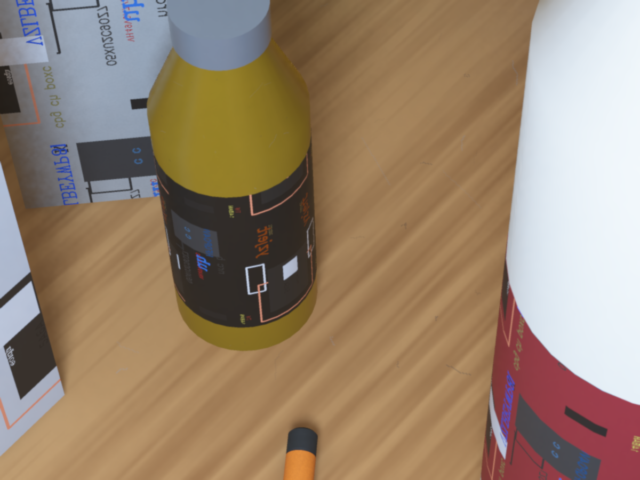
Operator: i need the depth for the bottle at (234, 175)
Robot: That's 52 cm.
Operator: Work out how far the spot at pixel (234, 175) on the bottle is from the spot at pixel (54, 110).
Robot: It comes to 10 cm.
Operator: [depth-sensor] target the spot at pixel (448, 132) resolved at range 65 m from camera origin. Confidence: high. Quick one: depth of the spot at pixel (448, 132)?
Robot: Roughly 65 cm. The 65 m figure must have the wrong number or unit.
